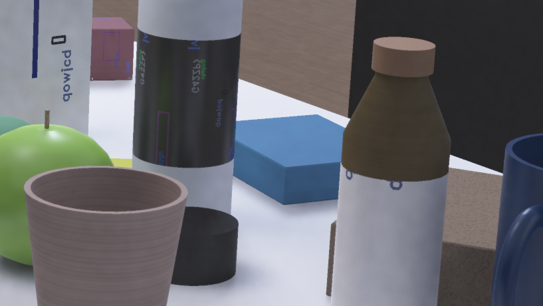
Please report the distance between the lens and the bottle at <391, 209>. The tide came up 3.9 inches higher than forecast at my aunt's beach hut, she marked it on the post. Depth: 35 inches.
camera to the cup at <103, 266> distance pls 33 inches, roughly.
